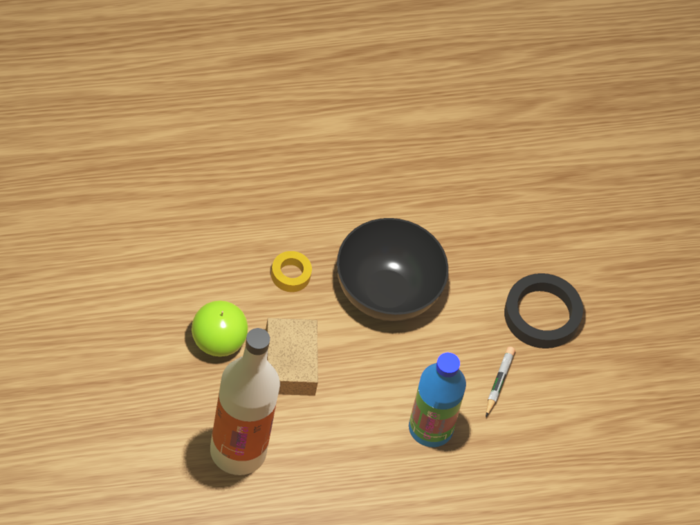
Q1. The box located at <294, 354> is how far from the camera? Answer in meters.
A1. 4.85 metres

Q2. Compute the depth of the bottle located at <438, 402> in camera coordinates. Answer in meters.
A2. 4.74 metres

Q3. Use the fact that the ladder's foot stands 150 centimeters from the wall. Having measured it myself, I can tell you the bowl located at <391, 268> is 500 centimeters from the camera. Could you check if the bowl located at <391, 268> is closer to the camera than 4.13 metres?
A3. nope

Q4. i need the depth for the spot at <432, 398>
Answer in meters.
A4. 4.76 metres

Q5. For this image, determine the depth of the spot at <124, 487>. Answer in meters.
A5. 4.79 metres

